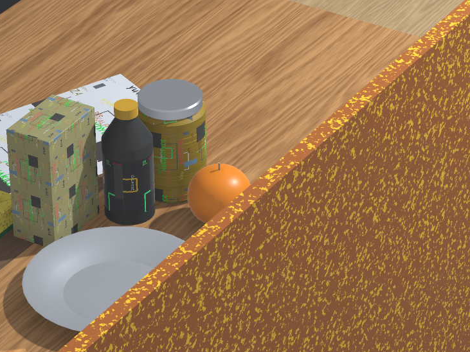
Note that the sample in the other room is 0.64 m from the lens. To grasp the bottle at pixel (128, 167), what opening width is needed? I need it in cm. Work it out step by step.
Distance ≈ 282.0 cm
Edge pixels: (102, 163), (153, 161)
Span in the image = √((153 - 102)² + (163 - 161)²) = 51 px
Focal length ≈ 2270 px
Real span = distance · span in the image / focal length = 282.0 · 51 / 2270 = 6.3 cm
